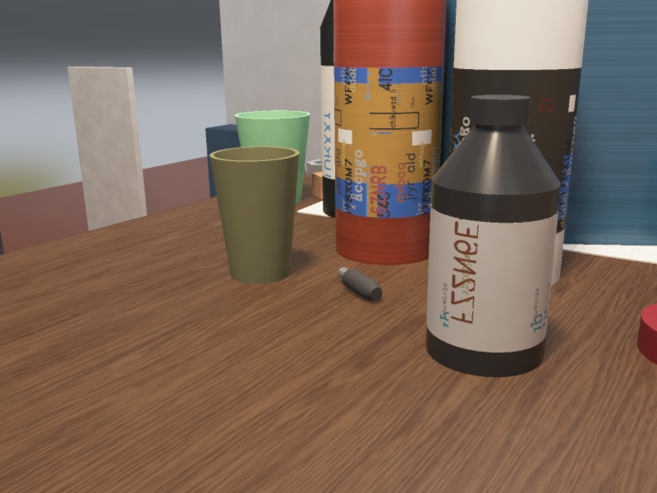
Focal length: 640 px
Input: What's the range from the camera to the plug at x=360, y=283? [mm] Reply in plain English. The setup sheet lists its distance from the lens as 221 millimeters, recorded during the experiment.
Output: That's 221 millimeters.
